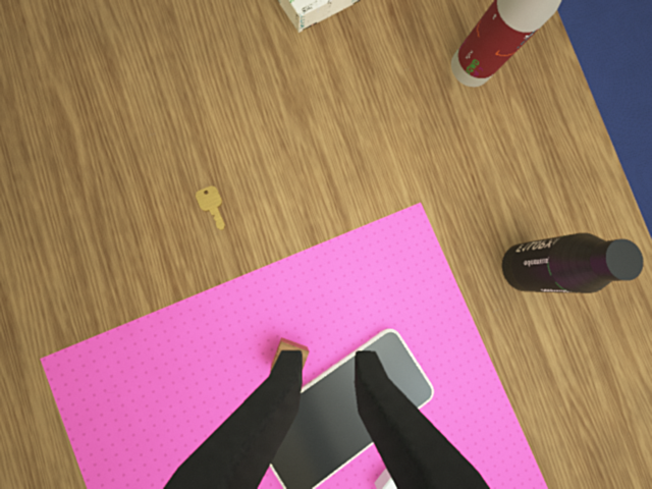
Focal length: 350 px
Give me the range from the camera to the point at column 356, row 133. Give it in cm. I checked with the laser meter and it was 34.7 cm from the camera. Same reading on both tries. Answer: That's given as 34.7 cm.
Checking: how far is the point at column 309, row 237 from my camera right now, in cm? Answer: The depth is 32.9 cm.
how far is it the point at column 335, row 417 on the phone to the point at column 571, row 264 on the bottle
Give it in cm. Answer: It comes to 22.8 cm.
